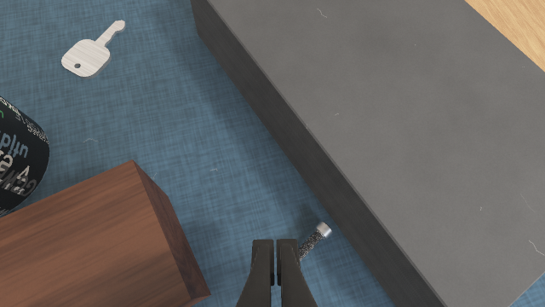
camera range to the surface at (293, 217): 18.7 cm
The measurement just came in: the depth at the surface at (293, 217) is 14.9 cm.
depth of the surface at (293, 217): 14.9 cm
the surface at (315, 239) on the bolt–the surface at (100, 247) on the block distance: 8.3 cm
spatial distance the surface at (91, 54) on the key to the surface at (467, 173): 18.5 cm
